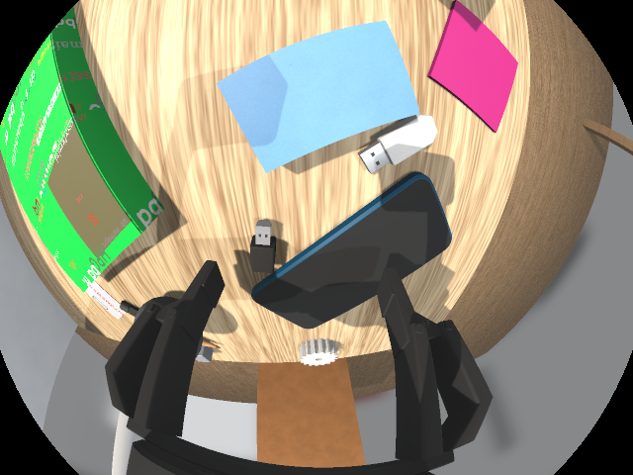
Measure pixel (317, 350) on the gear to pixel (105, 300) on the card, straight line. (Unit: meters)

0.259

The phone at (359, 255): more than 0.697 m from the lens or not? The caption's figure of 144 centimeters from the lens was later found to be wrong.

No.

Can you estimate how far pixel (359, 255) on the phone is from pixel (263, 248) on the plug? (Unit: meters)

0.058

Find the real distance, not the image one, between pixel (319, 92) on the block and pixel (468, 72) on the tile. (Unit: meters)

0.091

